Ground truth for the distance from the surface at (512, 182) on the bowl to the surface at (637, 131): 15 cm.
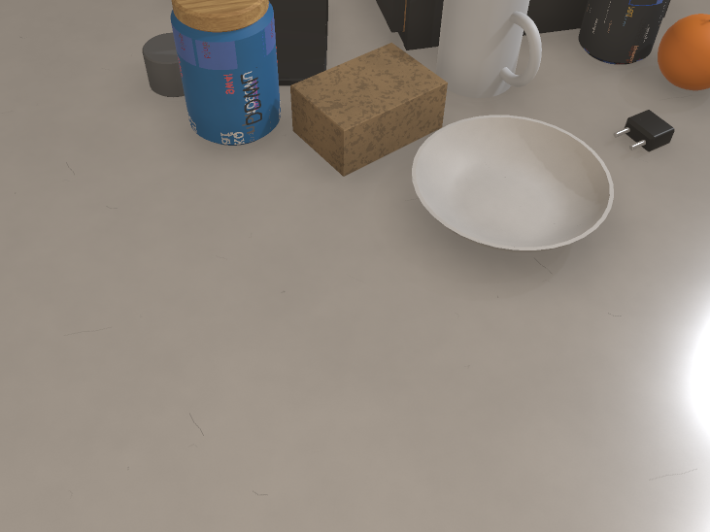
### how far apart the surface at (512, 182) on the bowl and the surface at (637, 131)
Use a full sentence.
The Euclidean distance from the surface at (512, 182) on the bowl to the surface at (637, 131) measures 15 cm.

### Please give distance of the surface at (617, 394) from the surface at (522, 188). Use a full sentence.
Measured in 3D, the distance from the surface at (617, 394) to the surface at (522, 188) is 23 cm.

